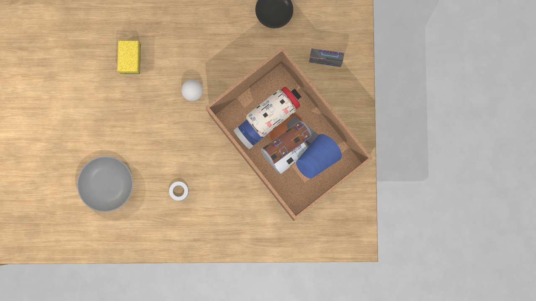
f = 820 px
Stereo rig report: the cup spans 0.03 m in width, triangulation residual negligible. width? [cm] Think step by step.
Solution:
Real size = 3.0 cm (your figure)
Answer: 3.0 cm
